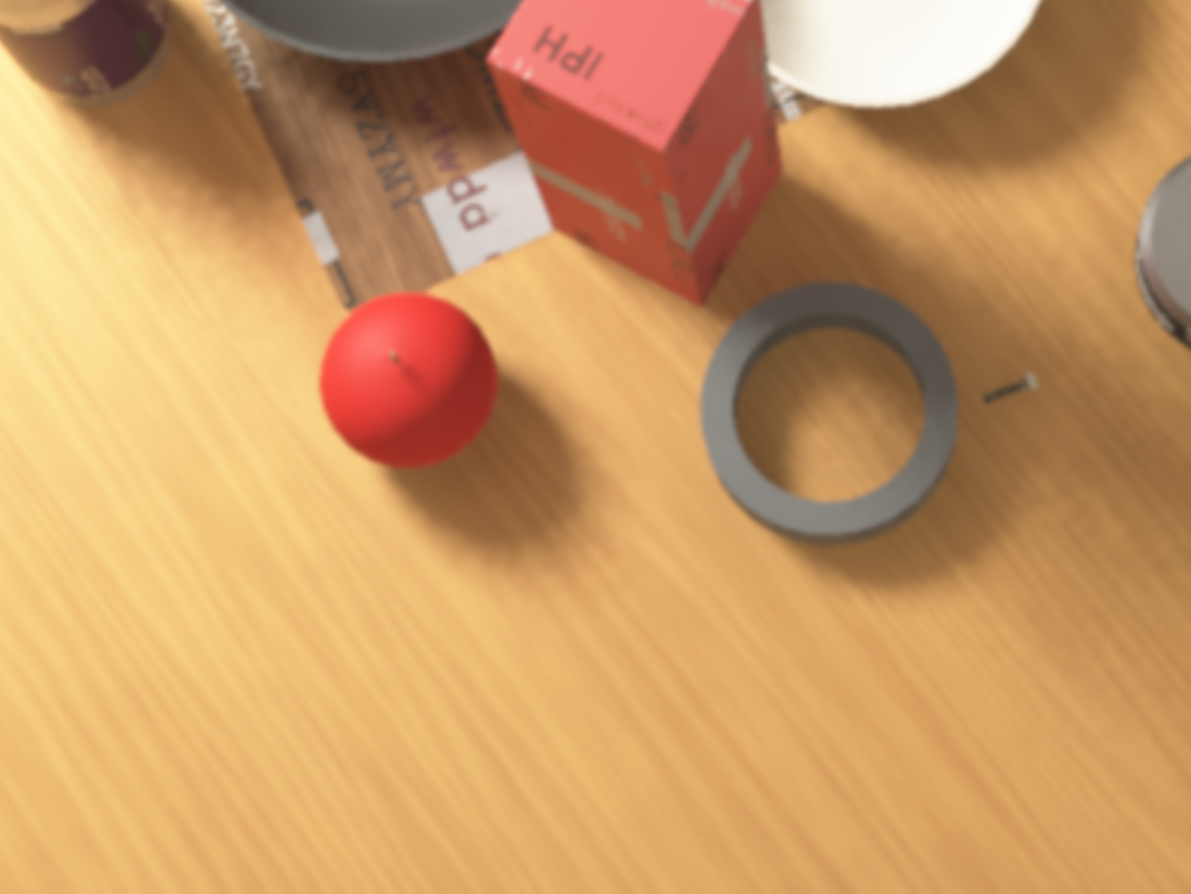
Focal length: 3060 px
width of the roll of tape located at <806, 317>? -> Approx. 0.1 m.
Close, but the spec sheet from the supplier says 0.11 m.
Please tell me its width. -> 0.11 m.
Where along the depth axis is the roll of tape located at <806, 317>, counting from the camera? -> Approx. 1.34 m.
